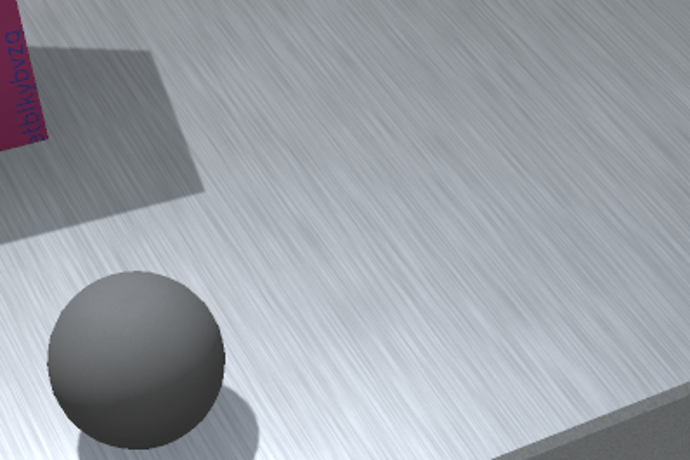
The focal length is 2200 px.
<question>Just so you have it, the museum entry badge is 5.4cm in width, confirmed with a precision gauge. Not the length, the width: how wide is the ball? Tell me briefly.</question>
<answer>3.9cm or so.</answer>
